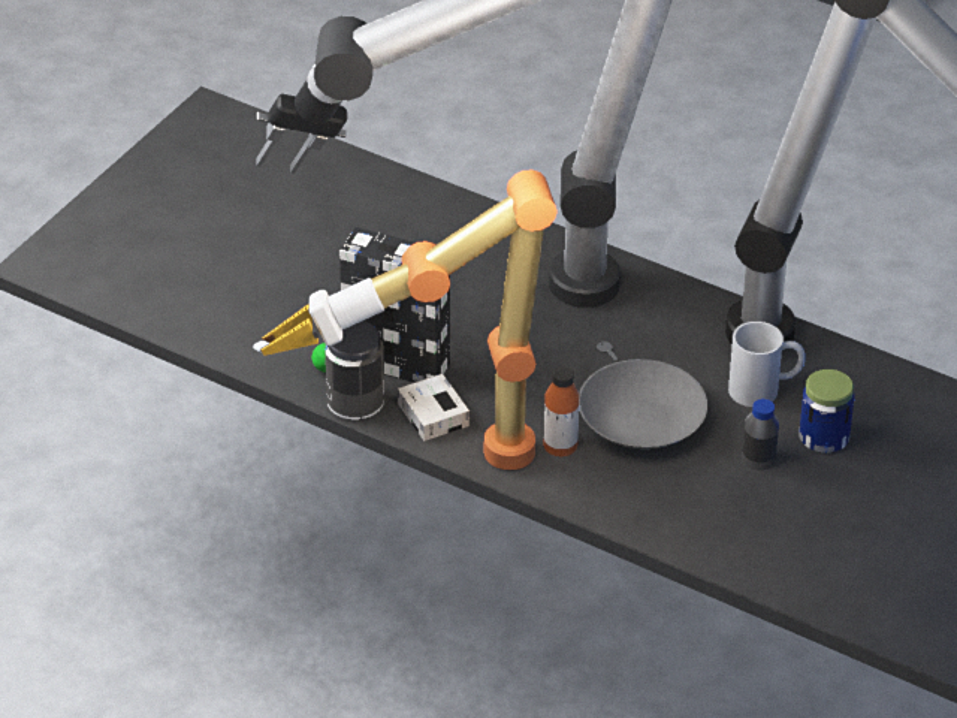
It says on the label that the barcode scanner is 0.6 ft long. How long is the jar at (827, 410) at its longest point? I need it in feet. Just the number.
0.4
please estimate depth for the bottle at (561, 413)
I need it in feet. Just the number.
14
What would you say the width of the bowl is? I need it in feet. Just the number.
0.6
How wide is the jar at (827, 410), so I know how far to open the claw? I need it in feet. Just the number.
0.2
